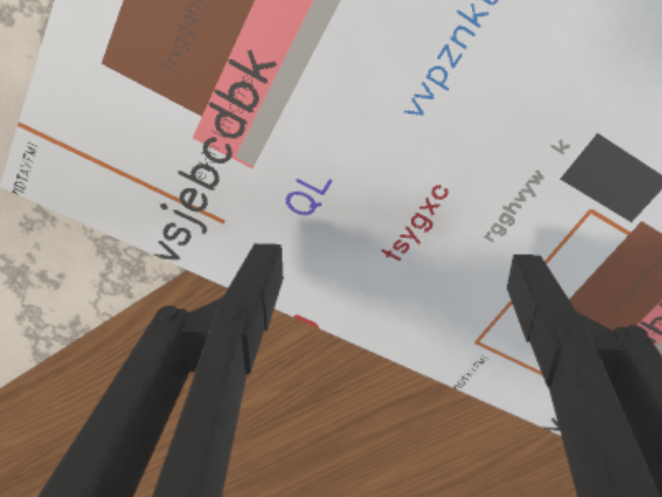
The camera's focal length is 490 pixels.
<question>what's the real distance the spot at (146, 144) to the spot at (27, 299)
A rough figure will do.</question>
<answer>3 inches.</answer>
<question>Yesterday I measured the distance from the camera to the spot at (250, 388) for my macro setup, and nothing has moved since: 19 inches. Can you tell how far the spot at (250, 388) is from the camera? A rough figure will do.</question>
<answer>19 inches.</answer>
